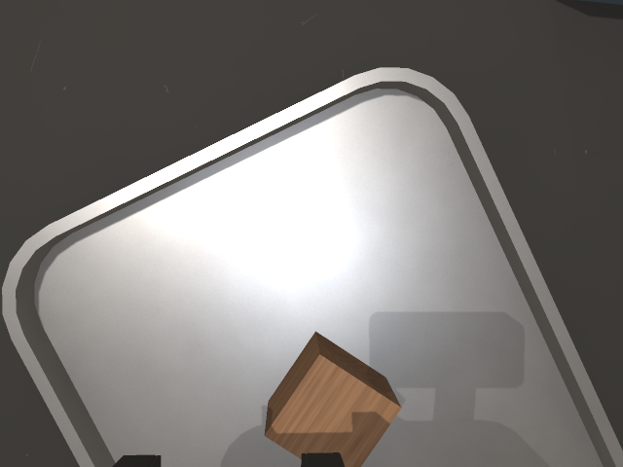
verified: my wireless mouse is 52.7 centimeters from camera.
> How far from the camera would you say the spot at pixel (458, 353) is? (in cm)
Close to 27.9 centimeters.
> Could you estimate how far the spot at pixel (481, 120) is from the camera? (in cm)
Somewhere near 27.5 centimeters.
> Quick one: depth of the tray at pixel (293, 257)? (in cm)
Maybe 27.3 centimeters.
